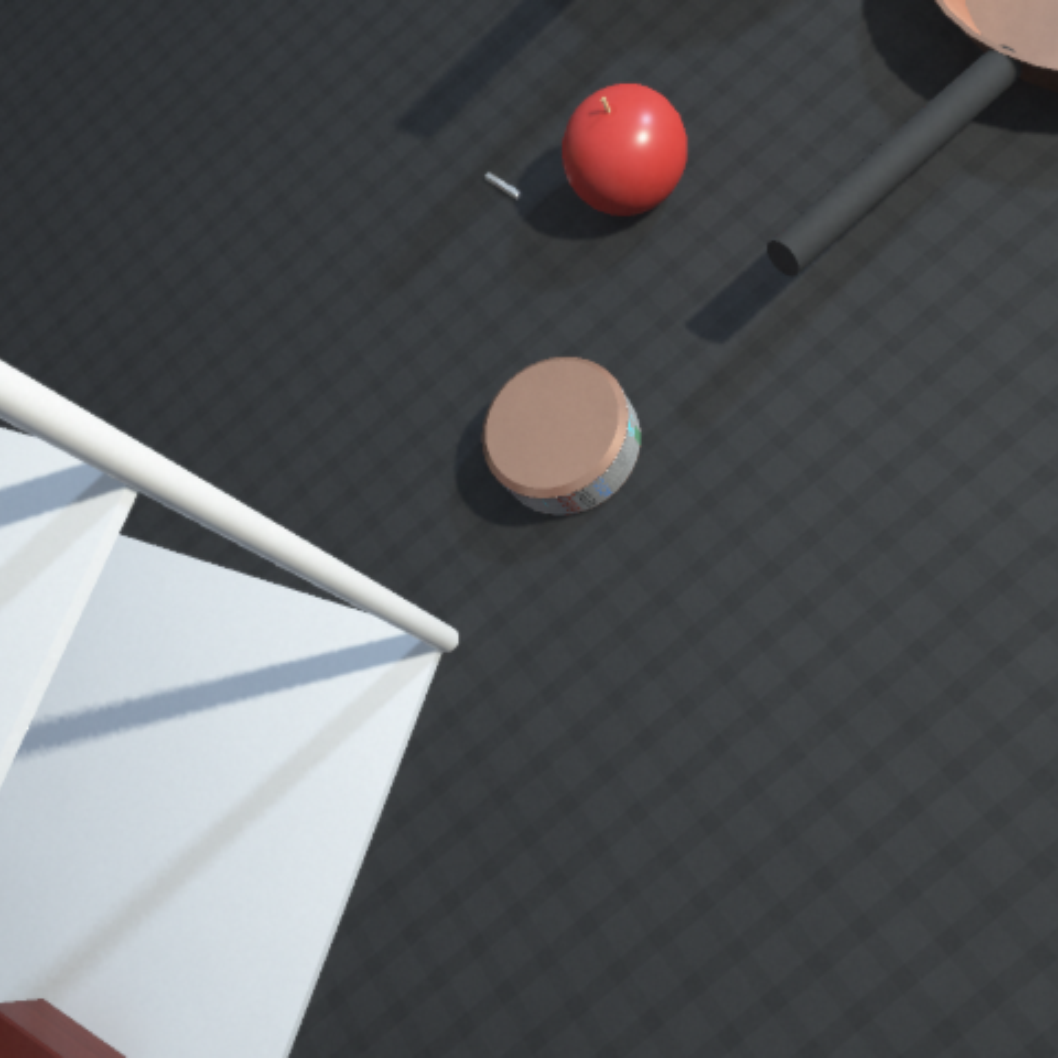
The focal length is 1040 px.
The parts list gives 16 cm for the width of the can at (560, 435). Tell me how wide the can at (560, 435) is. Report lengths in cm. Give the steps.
Actual size = 16.0 cm (given)
No estimate is needed, so the answer is 16.0 cm.
